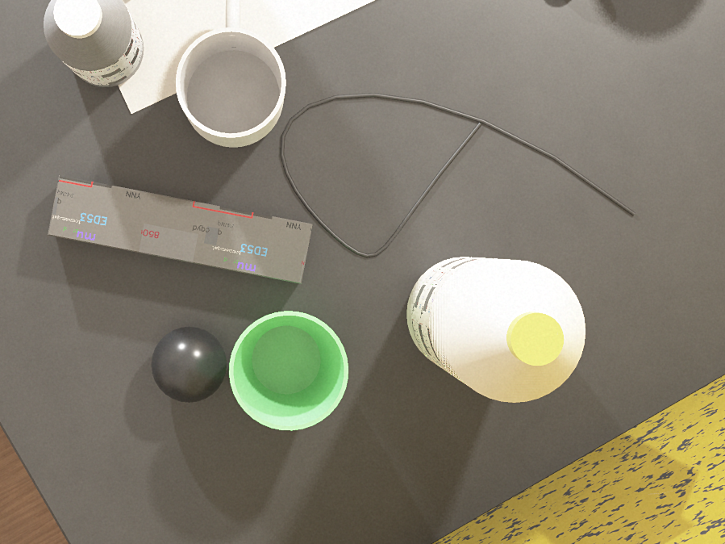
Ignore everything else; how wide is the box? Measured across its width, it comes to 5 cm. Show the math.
True size ~ 5.0 cm (from the question)
No estimate is needed, so the answer is 5.0 cm.
